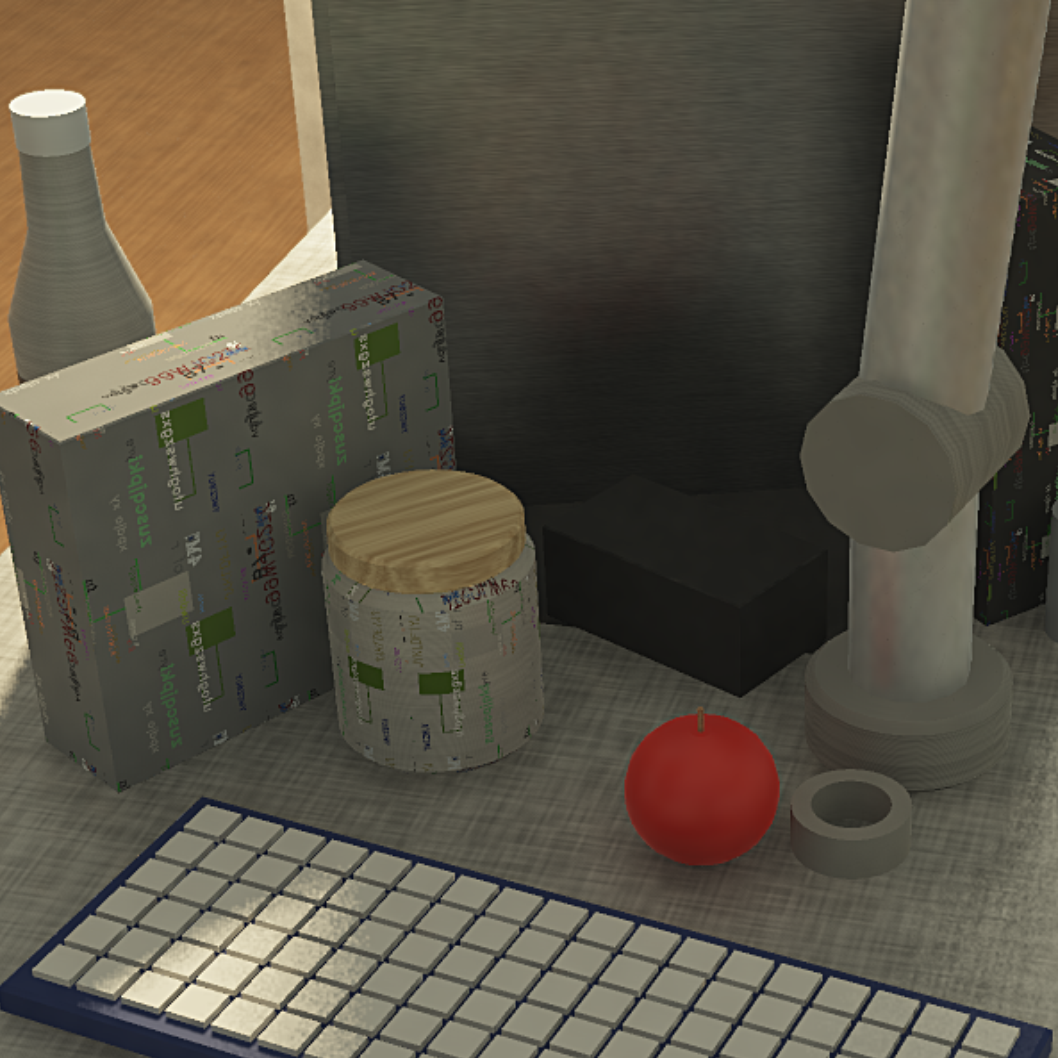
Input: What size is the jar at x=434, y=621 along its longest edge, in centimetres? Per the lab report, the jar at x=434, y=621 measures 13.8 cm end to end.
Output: 13.8
